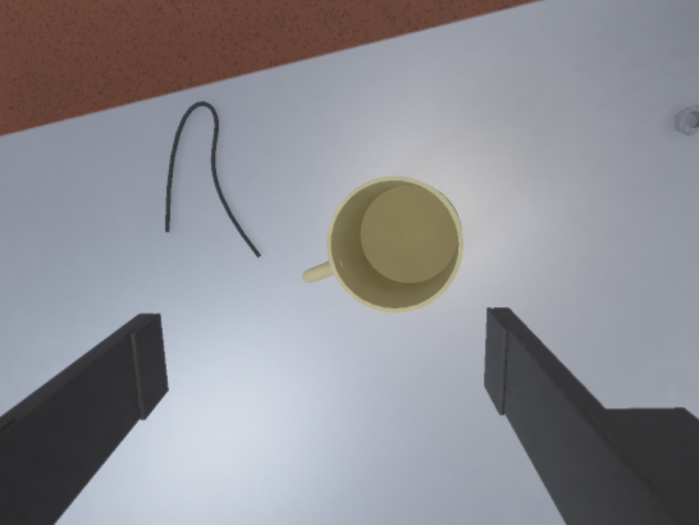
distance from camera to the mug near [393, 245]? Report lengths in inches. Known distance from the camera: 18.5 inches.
18.5 inches
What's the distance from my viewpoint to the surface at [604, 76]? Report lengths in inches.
16.5 inches
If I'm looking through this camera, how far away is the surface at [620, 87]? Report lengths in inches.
16.5 inches
